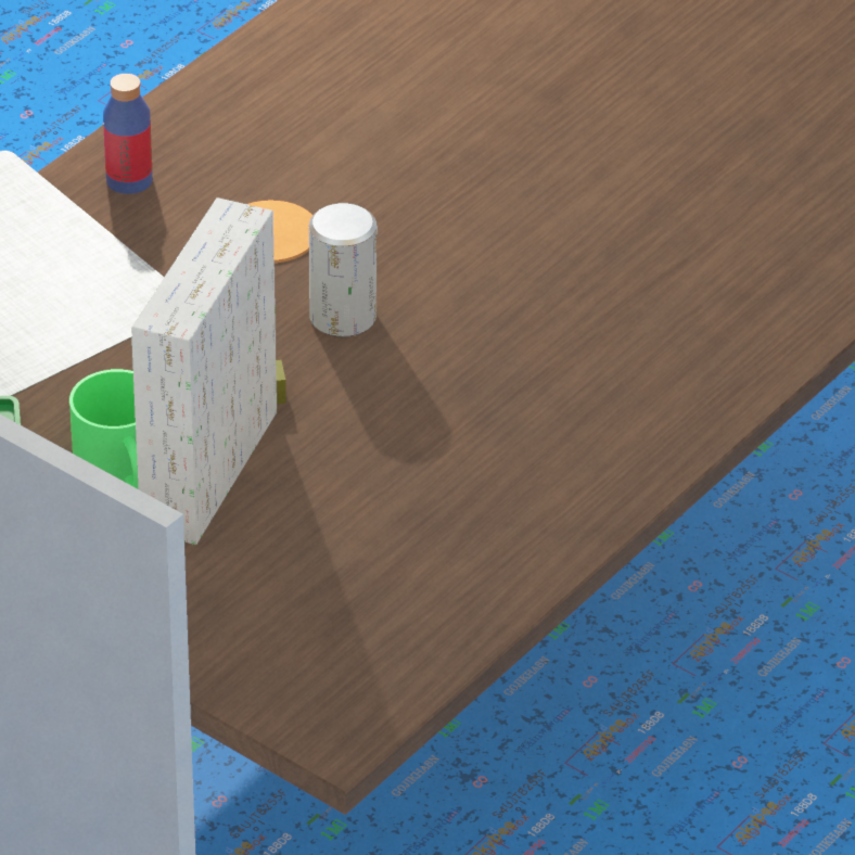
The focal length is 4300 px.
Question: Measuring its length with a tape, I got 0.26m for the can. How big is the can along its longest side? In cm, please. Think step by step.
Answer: True size = 26.0 cm, as given
So the length is 26.0 cm.
